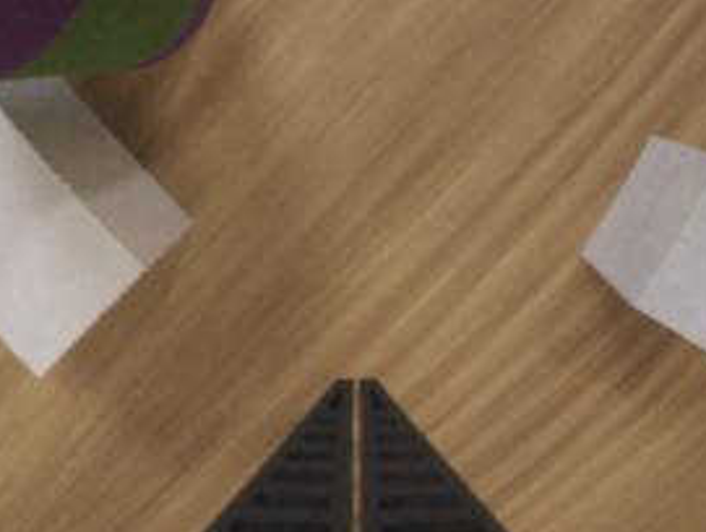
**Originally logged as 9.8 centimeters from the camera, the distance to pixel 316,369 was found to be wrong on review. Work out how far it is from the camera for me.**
About 19.3 centimeters.

